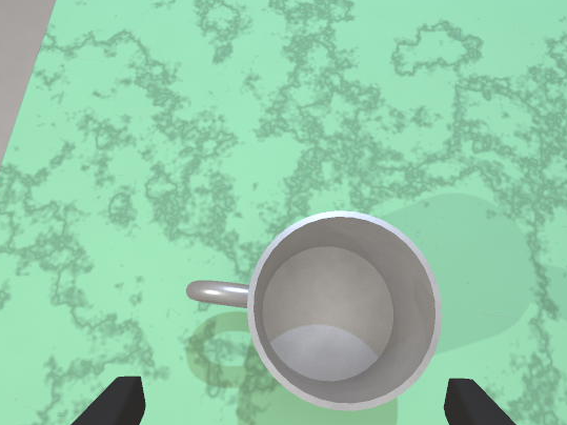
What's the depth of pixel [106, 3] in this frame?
Estimated at 329 millimeters.
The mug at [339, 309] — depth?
It's 258 millimeters away.
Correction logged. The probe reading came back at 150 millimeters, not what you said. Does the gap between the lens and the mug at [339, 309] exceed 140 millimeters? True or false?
True.
